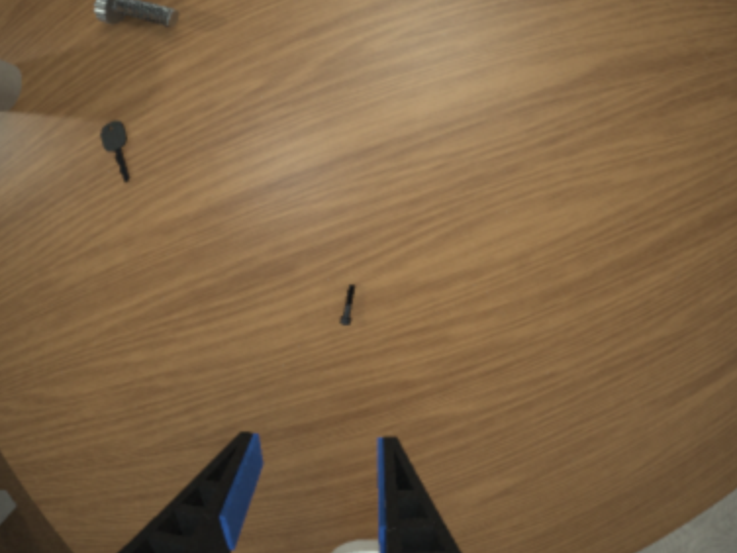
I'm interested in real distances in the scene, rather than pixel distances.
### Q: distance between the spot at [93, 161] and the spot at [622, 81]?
around 476 millimetres

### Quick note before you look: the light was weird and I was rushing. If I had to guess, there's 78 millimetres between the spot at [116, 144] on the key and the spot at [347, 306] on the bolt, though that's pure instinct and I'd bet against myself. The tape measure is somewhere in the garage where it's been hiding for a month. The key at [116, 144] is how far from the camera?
around 312 millimetres

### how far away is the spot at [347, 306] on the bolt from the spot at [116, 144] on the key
around 242 millimetres

